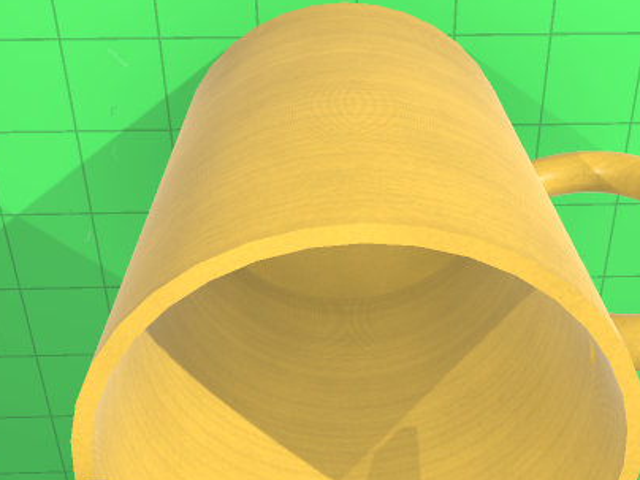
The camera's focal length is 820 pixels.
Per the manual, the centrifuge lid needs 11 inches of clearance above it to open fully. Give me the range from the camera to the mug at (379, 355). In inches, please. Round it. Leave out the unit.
9

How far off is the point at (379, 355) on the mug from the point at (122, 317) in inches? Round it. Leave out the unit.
4

